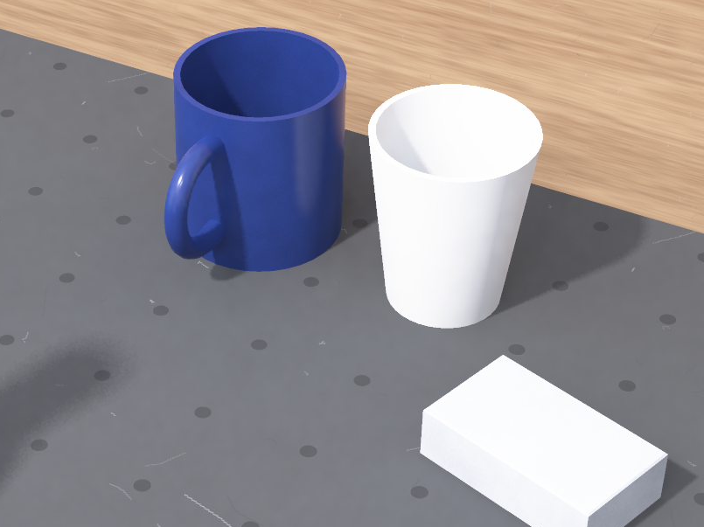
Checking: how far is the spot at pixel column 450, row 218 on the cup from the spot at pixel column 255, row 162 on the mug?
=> 9.2cm
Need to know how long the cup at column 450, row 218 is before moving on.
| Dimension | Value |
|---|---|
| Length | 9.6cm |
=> 9.6cm
